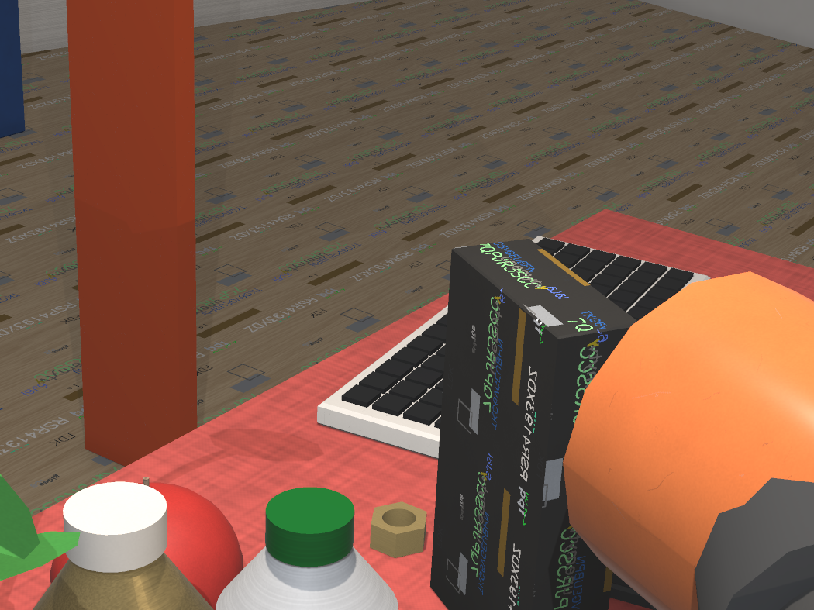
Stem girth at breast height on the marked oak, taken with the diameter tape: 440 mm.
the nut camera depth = 737 mm
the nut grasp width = 26 mm
